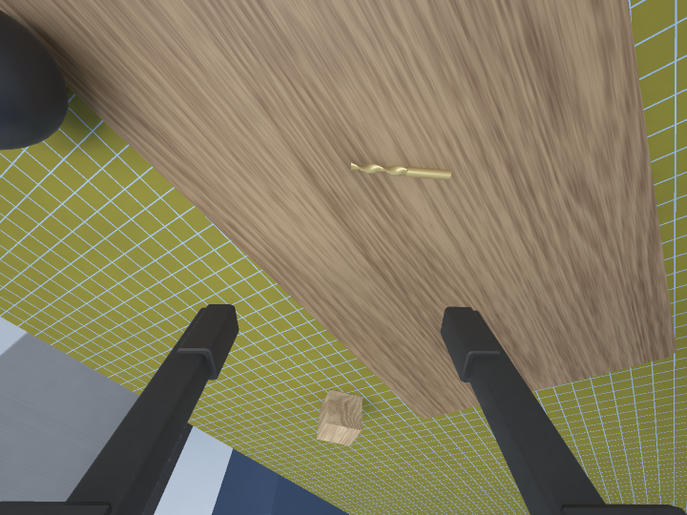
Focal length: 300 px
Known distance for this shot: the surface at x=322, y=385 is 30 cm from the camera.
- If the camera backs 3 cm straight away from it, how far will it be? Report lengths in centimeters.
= 33
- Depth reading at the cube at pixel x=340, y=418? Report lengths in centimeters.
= 28.2
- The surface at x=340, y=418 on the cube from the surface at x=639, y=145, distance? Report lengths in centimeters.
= 29
